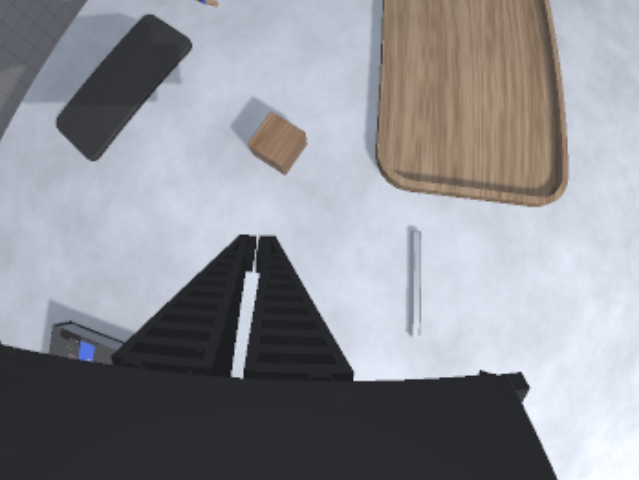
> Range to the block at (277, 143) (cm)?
about 29.1cm
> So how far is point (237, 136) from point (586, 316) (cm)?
about 33.9cm
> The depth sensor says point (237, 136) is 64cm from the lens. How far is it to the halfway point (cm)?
32cm
